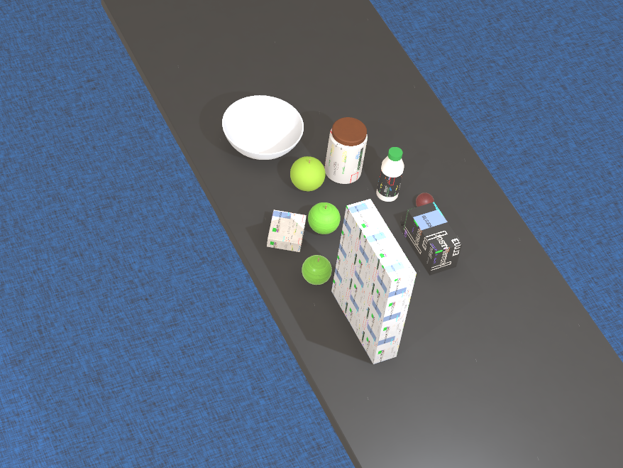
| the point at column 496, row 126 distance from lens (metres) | 4.79 |
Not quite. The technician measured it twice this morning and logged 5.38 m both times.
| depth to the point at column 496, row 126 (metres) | 5.38 |
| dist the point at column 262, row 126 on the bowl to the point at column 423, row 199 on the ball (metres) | 0.46 |
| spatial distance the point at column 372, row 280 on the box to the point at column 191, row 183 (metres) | 1.86 |
